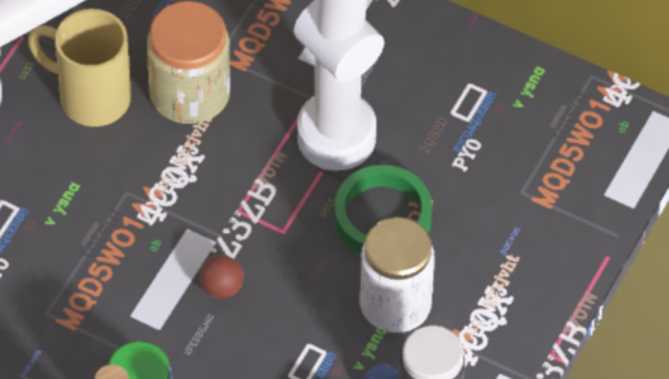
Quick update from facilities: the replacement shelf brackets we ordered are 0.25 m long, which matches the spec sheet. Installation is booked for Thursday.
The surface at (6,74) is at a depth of 3.9 m.
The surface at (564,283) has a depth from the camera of 3.7 m.
